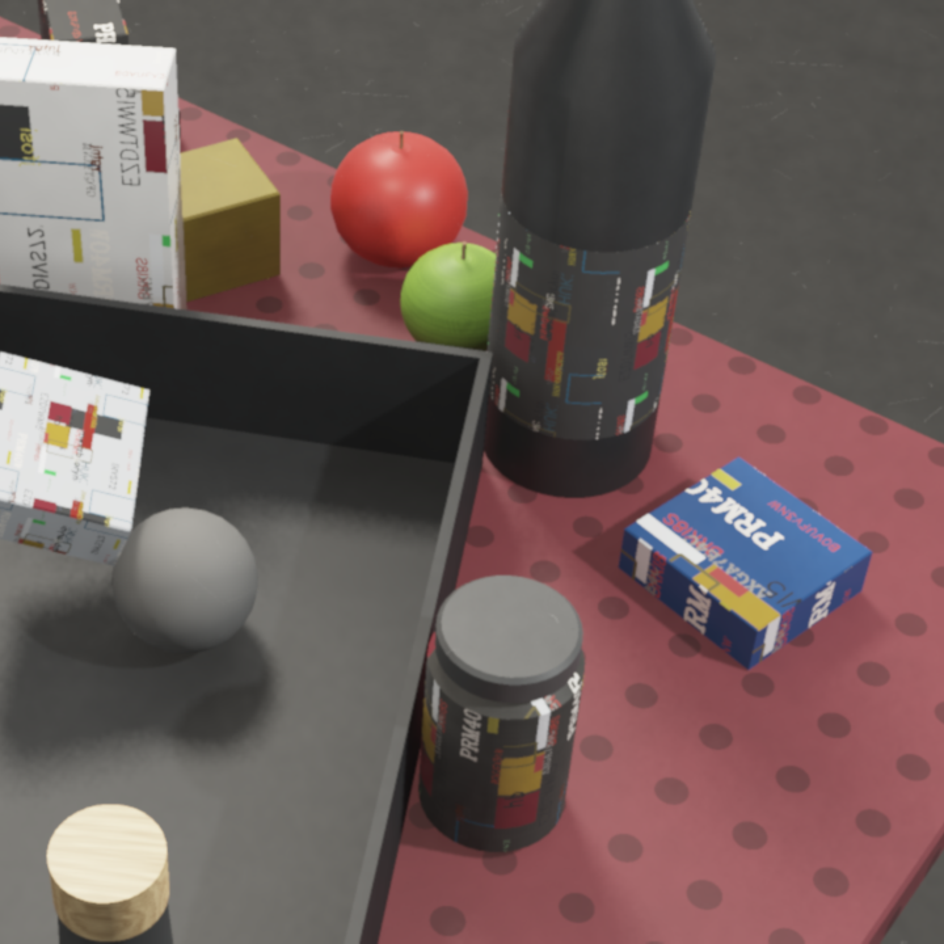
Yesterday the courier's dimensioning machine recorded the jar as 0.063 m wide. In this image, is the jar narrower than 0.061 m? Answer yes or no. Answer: No.
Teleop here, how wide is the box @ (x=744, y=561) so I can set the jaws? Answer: 0.092 m.
